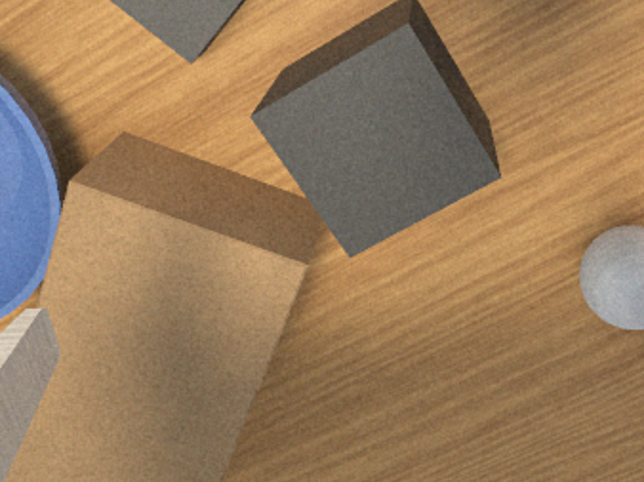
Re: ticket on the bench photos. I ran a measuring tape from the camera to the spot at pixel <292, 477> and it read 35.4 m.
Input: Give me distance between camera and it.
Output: It looks closer to 35.4 cm, so I'd double-check that 35.4 m.
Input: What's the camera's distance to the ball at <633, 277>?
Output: Around 25.3 cm
